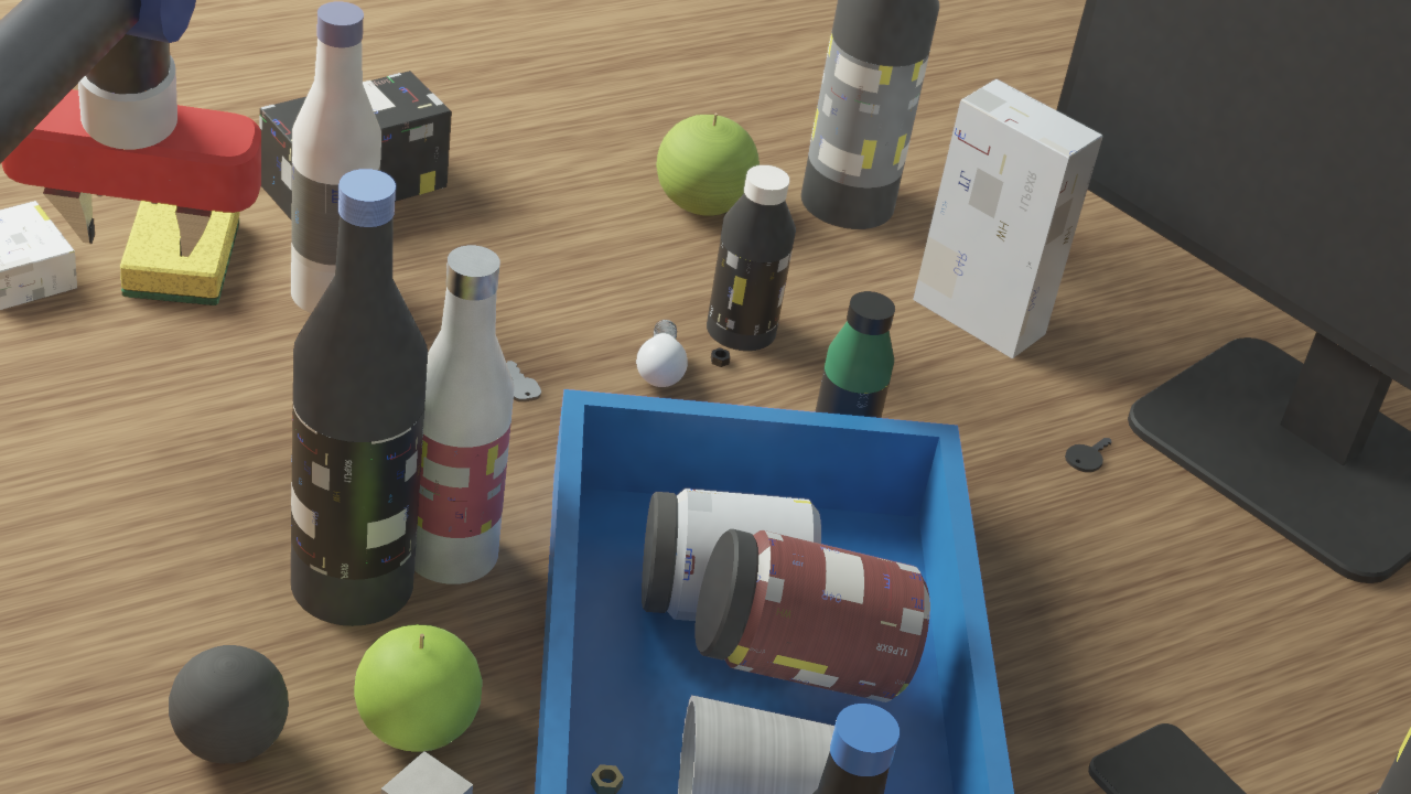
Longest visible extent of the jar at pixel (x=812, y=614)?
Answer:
It's 0.13 m long.
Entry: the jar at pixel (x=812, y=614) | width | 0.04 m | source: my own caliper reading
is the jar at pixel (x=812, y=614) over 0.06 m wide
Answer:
no
